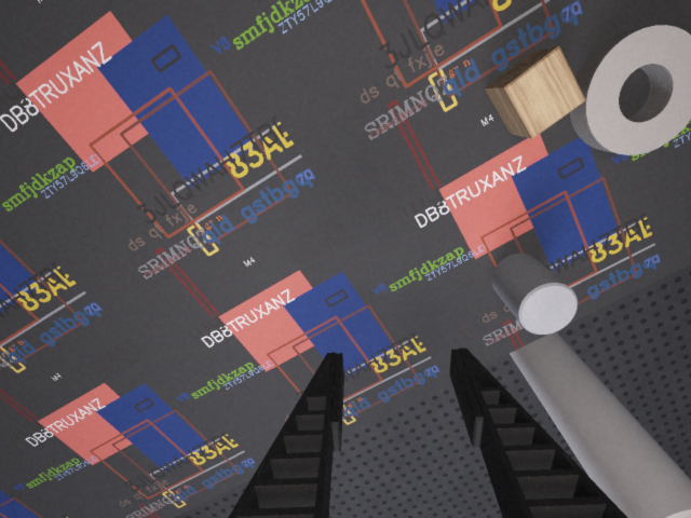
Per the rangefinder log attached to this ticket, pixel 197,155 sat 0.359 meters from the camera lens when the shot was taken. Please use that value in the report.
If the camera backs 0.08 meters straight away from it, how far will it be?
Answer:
0.439 meters
